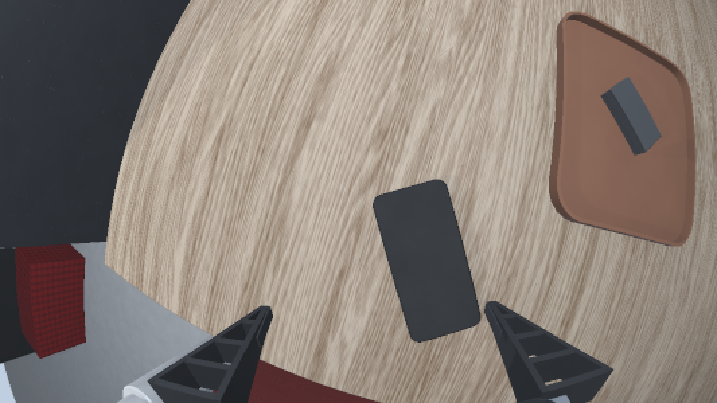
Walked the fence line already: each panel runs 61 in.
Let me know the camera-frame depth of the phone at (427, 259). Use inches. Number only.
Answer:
10.1
